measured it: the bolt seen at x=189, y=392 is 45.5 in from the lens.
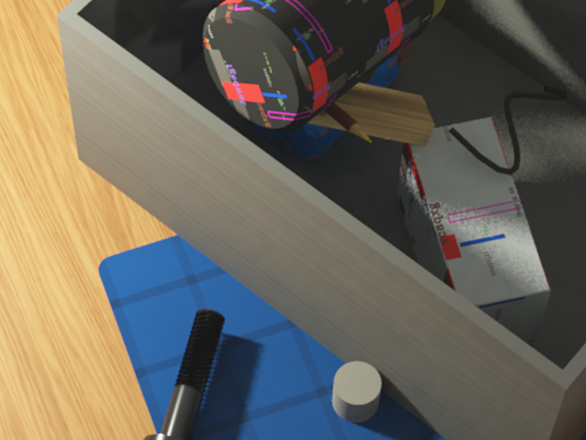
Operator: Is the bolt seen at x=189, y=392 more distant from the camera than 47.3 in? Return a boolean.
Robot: False
